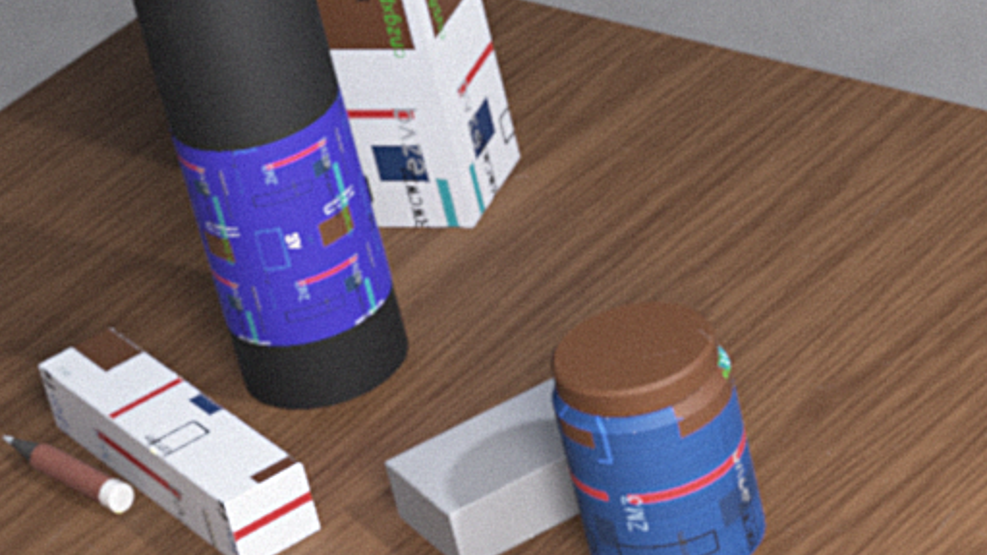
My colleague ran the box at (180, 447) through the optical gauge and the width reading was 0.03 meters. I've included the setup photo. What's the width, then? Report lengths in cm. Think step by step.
Real size = 3.0 cm (given)
There's nothing to calculate: the width is 3.0 cm.
